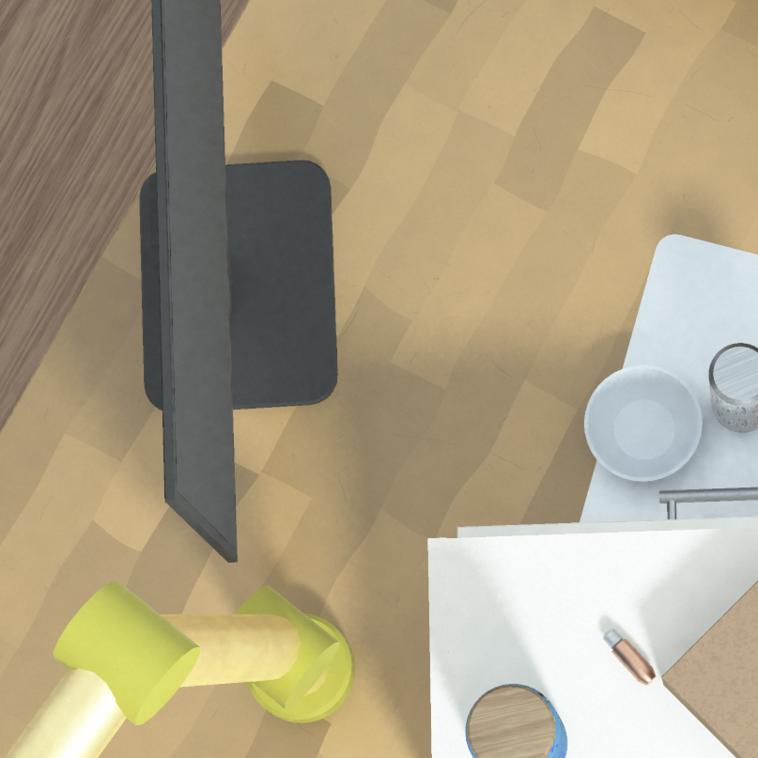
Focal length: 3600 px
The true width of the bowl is 0.1 metres.
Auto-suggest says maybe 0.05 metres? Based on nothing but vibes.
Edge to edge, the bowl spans 0.1 metres.
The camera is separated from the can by 2.99 metres.
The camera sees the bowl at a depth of 3.12 metres.
